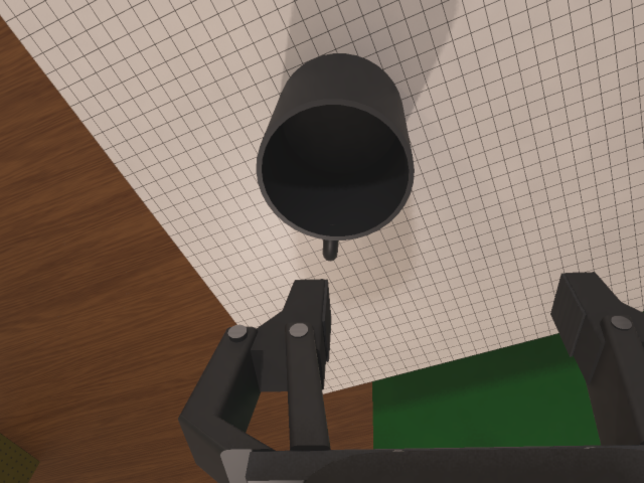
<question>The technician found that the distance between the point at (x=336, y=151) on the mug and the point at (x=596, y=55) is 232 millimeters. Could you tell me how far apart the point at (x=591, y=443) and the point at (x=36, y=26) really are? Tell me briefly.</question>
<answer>It comes to 918 millimeters.</answer>
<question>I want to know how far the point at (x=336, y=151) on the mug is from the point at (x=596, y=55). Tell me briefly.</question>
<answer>232 millimeters</answer>
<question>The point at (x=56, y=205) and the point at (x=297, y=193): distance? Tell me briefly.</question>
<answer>1552 millimeters</answer>
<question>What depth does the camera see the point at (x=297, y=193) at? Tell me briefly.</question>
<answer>That's 410 millimeters.</answer>
